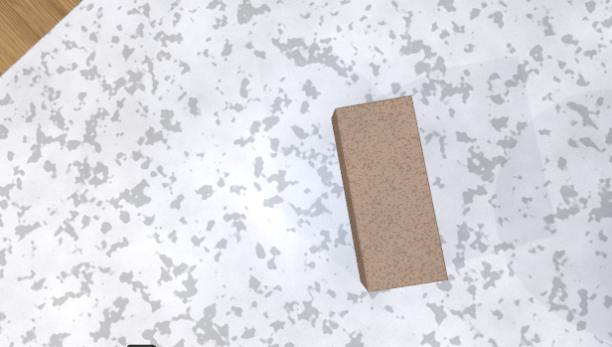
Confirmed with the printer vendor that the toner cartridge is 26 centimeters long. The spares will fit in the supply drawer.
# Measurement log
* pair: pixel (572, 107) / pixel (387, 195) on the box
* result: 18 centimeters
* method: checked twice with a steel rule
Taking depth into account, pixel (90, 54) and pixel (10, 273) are 19.9 centimeters apart.
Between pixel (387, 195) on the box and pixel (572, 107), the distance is 18 centimeters.
